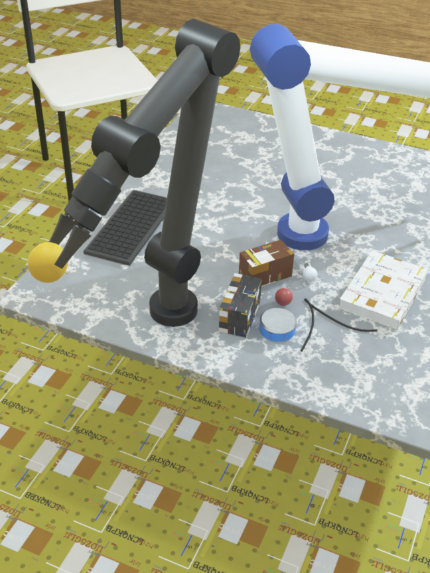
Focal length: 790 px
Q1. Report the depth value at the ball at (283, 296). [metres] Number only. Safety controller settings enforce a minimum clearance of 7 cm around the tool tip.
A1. 1.88

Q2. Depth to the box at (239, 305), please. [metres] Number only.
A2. 1.79

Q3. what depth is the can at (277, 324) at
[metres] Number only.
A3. 1.81

